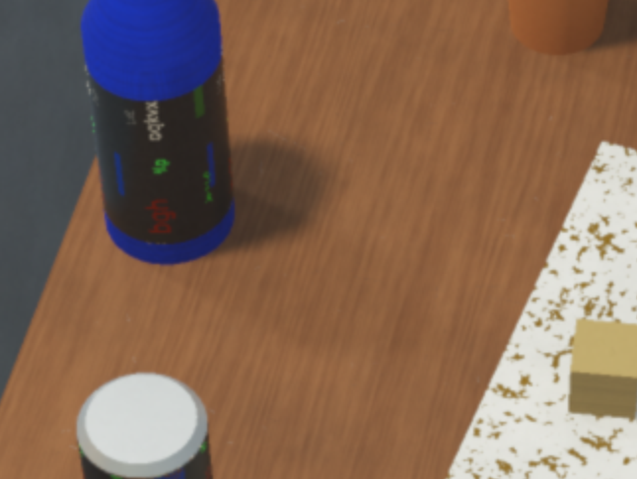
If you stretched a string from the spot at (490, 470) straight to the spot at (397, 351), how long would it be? Approx. 0.08 meters.
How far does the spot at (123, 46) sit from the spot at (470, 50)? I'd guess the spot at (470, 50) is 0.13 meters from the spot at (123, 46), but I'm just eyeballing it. Approx. 0.25 meters.
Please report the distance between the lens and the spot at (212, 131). Approx. 1.47 meters.
